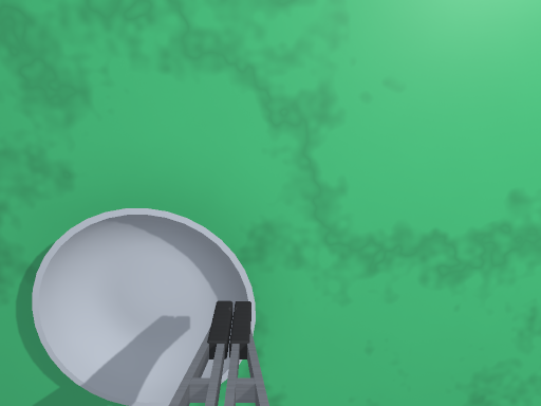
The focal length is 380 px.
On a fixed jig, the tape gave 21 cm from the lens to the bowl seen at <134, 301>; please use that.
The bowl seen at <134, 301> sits 21 cm from the camera.
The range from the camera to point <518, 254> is 22 cm.
